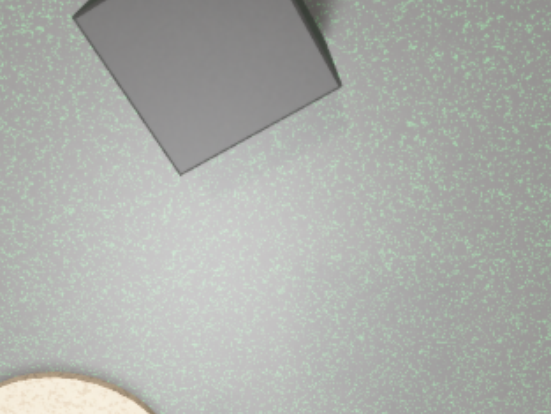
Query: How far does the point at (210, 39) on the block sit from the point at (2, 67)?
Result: 0.096 m.
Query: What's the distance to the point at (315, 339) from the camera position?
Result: 0.319 m.
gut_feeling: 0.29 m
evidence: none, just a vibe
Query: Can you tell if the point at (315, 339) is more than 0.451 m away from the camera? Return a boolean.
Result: False
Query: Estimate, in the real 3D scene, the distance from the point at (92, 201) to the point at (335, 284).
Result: 0.101 m.
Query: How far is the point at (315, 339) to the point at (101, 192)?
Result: 0.107 m.
